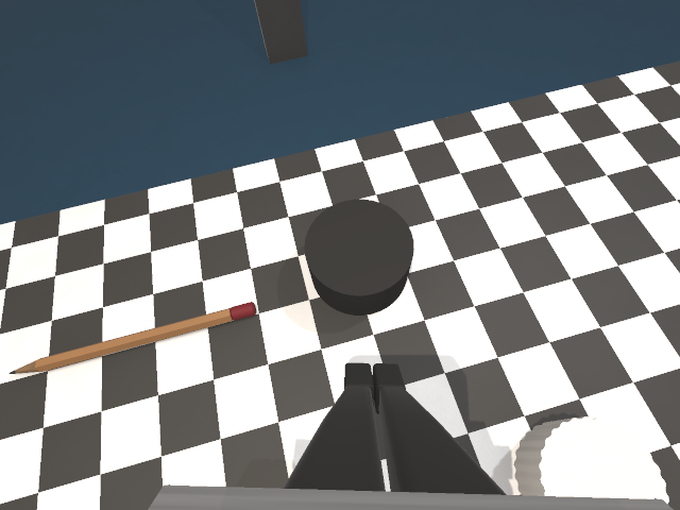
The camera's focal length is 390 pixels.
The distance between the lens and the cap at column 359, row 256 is 20.1 cm.
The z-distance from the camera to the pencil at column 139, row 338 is 21.2 cm.
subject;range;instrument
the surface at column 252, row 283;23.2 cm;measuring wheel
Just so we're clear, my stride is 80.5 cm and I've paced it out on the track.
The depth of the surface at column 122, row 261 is 24.3 cm.
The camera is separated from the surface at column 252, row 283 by 23.2 cm.
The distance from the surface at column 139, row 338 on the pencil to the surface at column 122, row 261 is 5.8 cm.
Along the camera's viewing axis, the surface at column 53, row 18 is 150.8 cm out.
